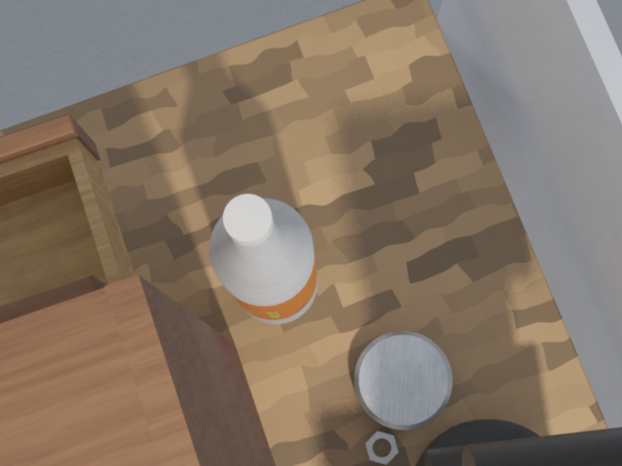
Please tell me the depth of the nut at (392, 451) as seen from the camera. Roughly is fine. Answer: 0.87 m
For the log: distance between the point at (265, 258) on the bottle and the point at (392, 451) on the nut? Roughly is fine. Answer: 0.28 m
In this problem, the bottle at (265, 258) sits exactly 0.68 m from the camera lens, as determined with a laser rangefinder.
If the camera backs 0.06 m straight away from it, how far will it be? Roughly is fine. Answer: 0.74 m
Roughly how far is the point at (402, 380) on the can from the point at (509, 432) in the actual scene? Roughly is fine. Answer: 0.1 m
